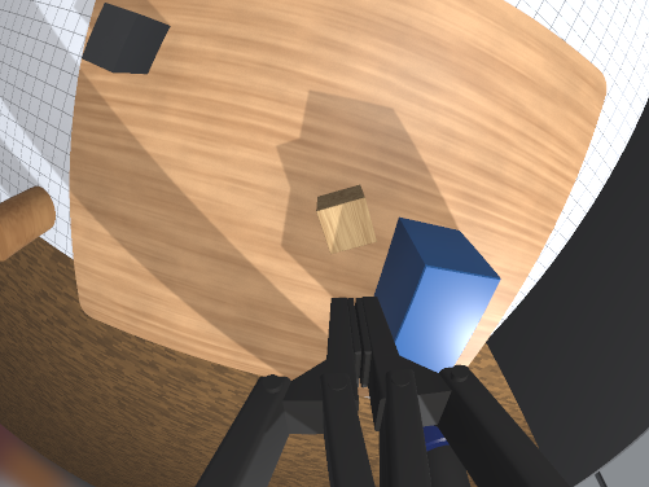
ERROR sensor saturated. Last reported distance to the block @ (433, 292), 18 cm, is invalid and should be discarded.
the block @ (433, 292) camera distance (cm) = 17
